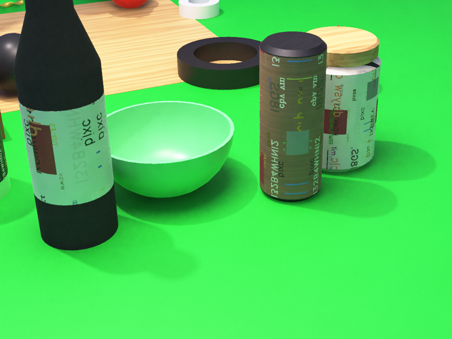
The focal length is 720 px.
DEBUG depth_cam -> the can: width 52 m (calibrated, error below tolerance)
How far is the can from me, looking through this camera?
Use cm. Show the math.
52 m can't be right, so I'll go by the picture.
Real size ~ 5.2 cm
Edges: (259, 116), (324, 116)
Apparent size = 324 - 259 = 65 px
Depth = focal length * real size / apparent size = 720 * 5.2 / 65 = 57.6 cm
